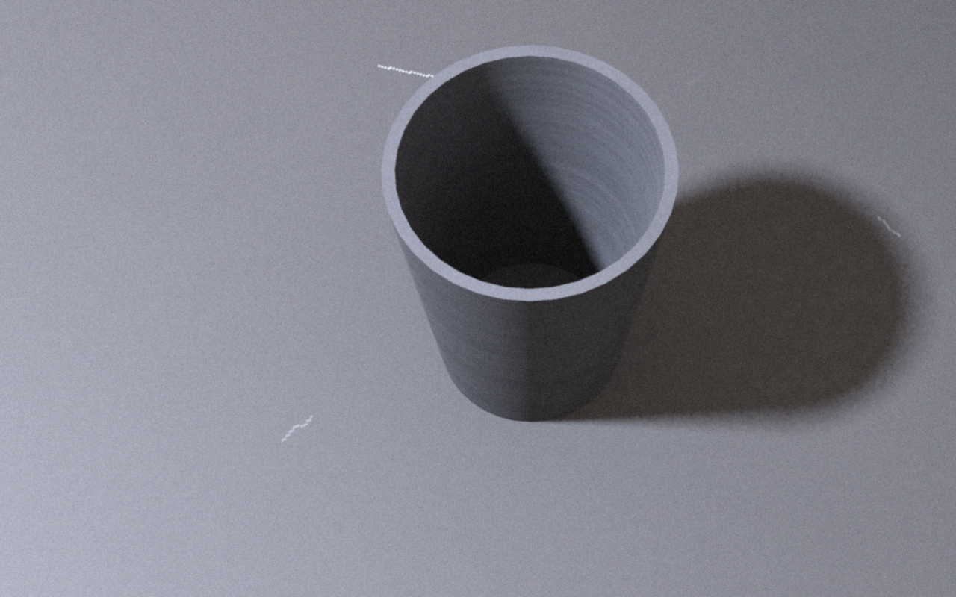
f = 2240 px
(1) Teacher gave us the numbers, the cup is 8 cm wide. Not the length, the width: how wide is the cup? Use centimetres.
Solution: 8 cm
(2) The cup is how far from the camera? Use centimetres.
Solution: approx. 71 cm
